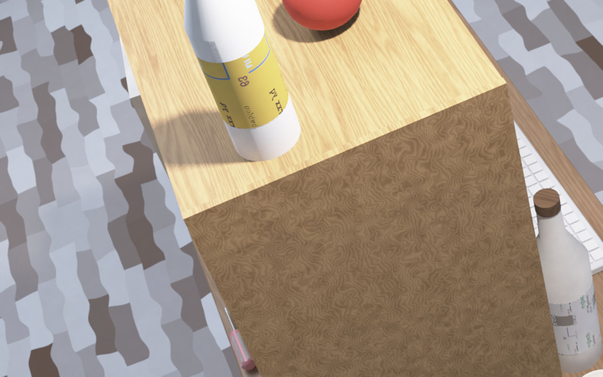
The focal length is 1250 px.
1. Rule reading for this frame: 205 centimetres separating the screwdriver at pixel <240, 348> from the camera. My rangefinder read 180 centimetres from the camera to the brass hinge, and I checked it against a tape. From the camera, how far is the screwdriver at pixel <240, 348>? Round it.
205 centimetres
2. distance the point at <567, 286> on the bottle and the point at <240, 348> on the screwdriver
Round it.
Approx. 58 centimetres
